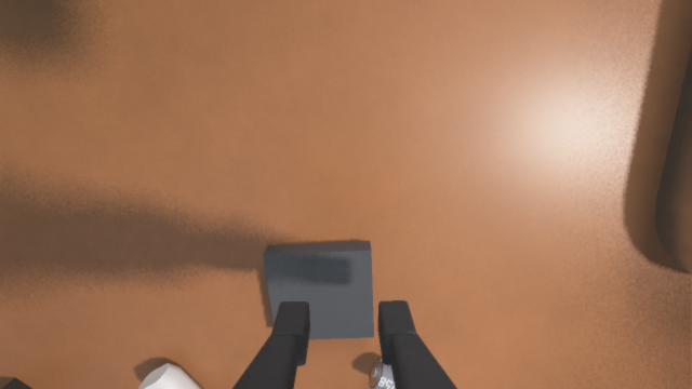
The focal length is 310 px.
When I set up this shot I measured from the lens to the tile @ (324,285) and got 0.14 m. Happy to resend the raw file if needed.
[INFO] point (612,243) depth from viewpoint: 0.141 m.
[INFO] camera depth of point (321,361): 0.165 m.
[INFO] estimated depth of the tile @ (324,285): 0.14 m.
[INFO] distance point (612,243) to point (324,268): 0.13 m.
